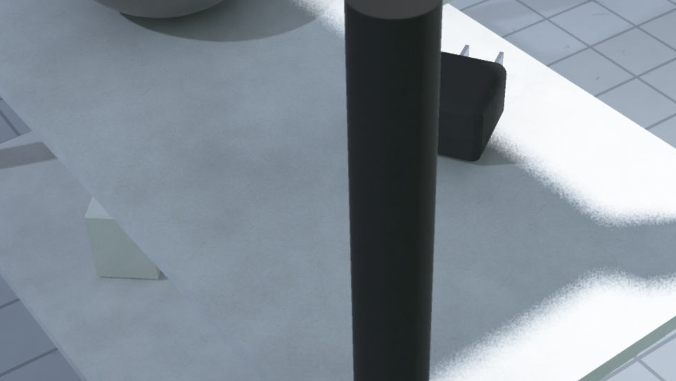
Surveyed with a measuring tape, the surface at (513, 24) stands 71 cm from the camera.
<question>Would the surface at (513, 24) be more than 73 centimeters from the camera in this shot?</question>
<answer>No</answer>
